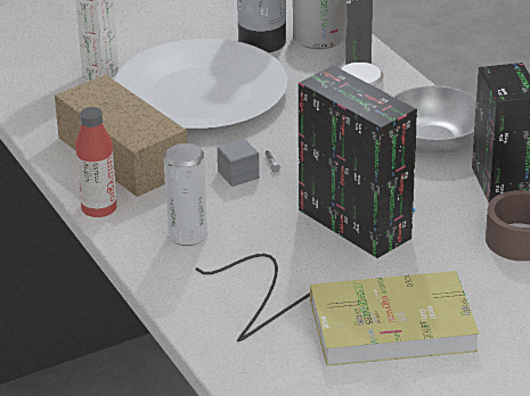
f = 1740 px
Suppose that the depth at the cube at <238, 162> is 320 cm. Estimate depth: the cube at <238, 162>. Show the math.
Depth = 320.0 cm, as given
Answer: 320.0 cm
